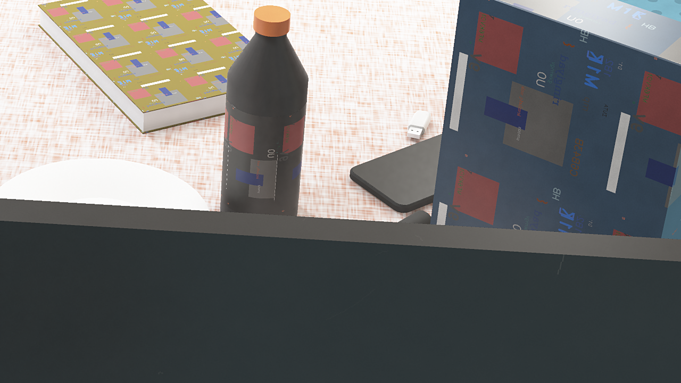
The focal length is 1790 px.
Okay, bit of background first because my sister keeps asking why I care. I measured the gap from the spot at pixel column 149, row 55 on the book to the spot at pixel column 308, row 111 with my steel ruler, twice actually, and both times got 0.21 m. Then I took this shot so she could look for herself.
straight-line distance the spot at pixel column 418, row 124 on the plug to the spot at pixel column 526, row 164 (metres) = 0.5
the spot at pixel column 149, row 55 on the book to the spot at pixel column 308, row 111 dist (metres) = 0.21
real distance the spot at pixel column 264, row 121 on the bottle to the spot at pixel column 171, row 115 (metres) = 0.27
